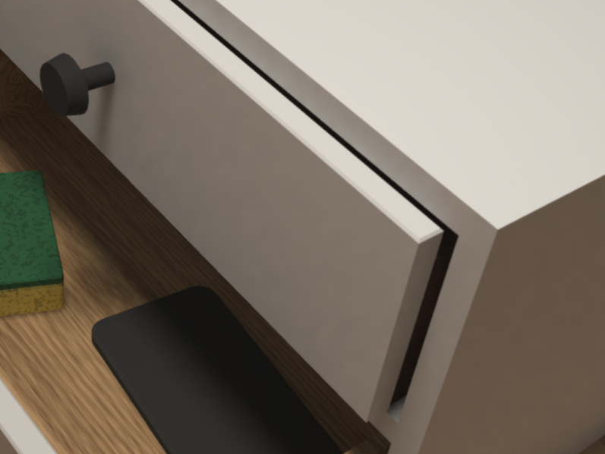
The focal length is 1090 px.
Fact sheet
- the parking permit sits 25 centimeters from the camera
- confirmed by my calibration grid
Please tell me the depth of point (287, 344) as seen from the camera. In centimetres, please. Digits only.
60.4
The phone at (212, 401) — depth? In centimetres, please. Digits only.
55.7
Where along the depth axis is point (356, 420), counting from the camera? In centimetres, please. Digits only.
57.2
